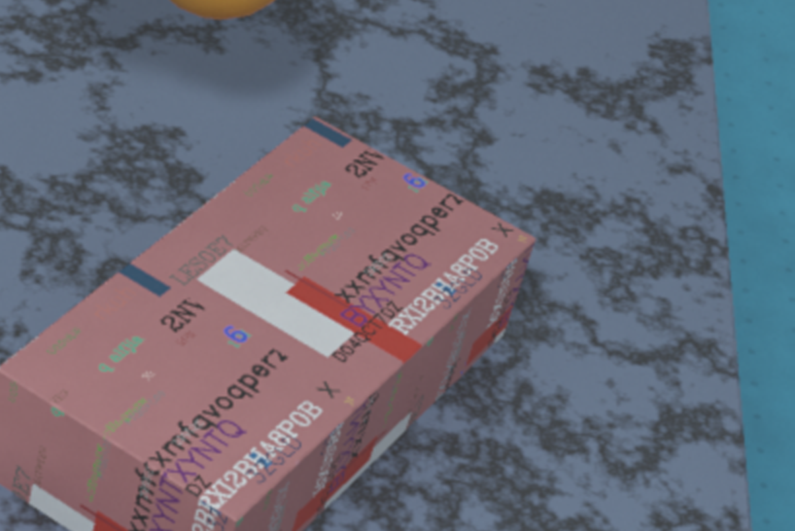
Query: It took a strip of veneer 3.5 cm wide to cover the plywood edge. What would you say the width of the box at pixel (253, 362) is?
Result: 12 cm.
